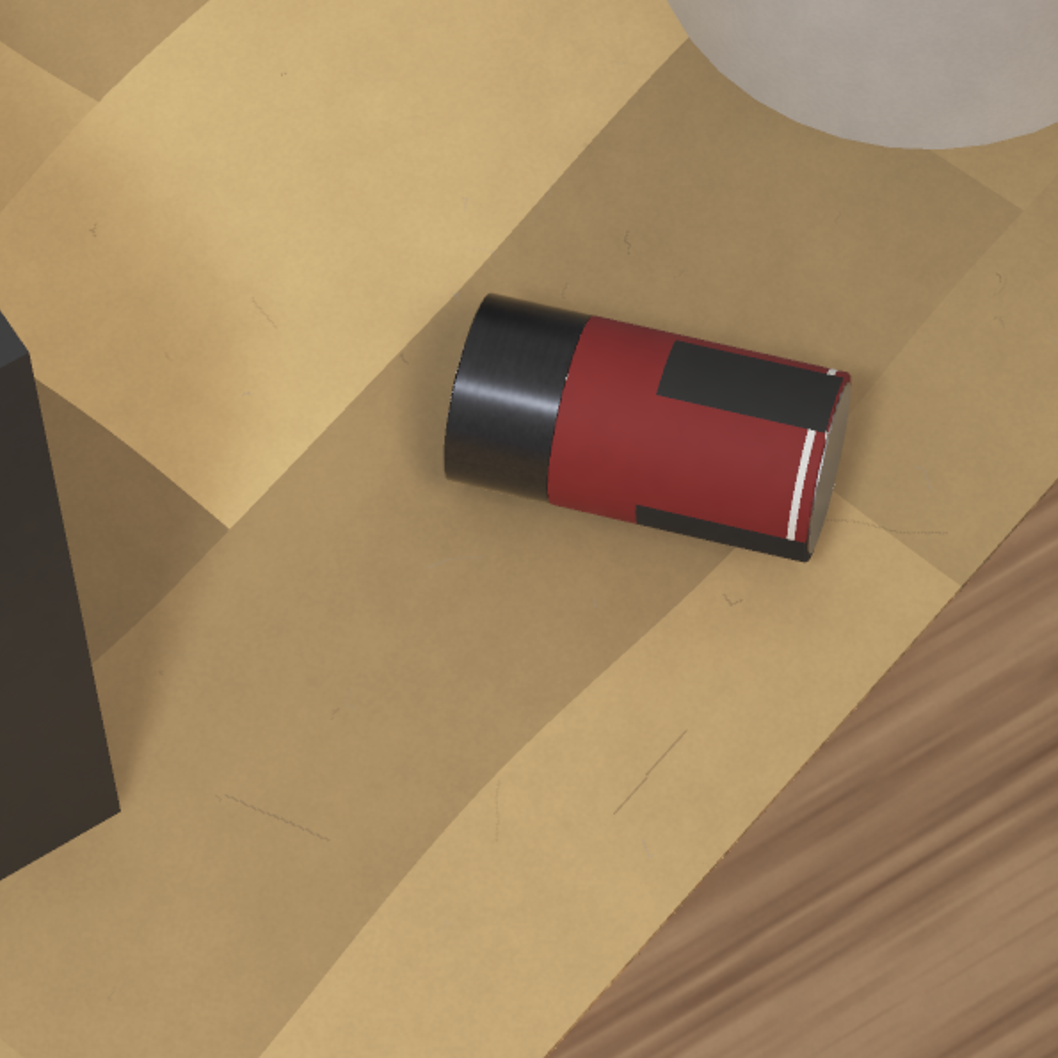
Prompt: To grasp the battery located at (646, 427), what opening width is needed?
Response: 25 millimetres.

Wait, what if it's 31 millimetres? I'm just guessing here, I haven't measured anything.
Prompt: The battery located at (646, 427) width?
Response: 25 millimetres.

